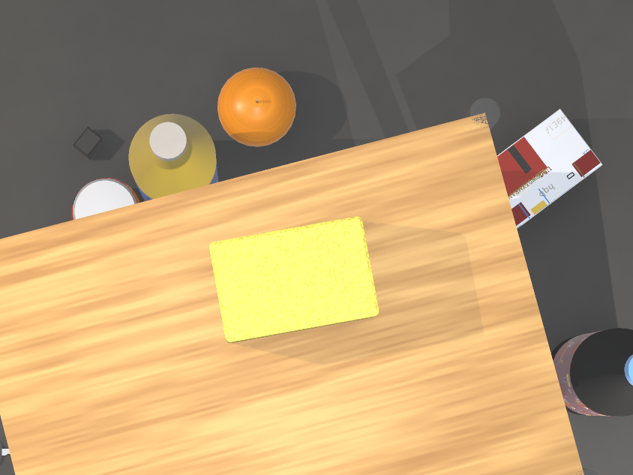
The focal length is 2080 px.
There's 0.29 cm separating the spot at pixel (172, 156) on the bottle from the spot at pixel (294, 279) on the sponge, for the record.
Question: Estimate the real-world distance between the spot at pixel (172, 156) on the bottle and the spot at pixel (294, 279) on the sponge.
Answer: That 0.29 cm doesn't fit this picture. I'd estimate 0.29 meters.

